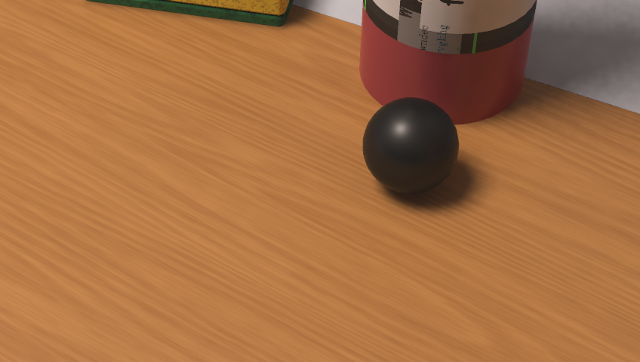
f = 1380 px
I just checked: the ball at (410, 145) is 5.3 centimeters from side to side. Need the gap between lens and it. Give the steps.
Actual size = 5.3 cm, as given
Opposite edges: (376, 179), (444, 111)
Apparent size = √((444 − 376)² + (179 − 111)²) = 96 px
Depth = focal length × actual size / apparent size = 1380 × 5.3 / 96 = 76.2 cm
